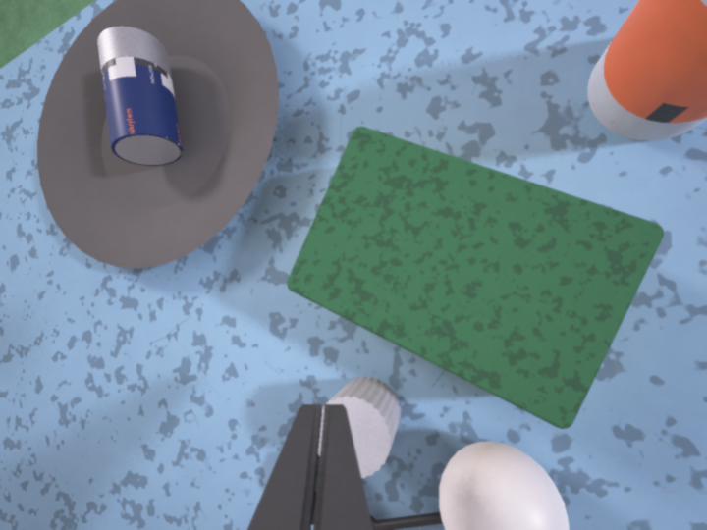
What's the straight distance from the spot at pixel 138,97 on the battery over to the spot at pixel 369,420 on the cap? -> 186 millimetres
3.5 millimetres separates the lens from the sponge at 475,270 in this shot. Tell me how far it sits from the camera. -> That 3.5 millimetres doesn't fit this picture. I'd estimate 114 millimetres.
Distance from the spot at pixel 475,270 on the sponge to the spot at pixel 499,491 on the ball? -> 72 millimetres
